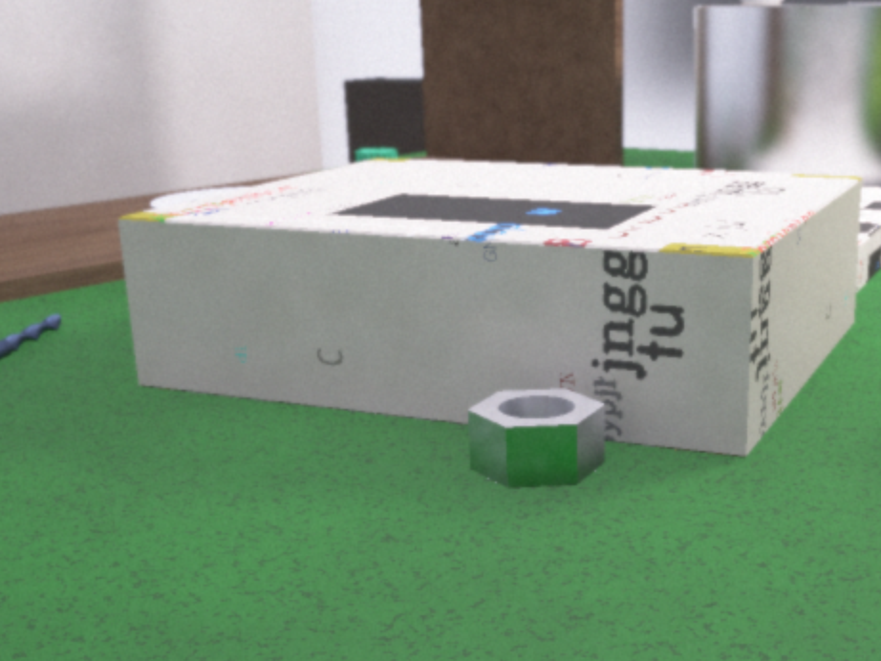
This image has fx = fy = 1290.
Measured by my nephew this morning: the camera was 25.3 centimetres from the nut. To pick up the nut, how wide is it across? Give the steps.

Distance ≈ 25.3 cm (as stated)
Edges: (469, 437), (604, 437)
Size in the image = 604 - 469 = 135 px
Real size = distance · size in the image / focal length = 25.3 · 135 / 1290 = 2.6 cm
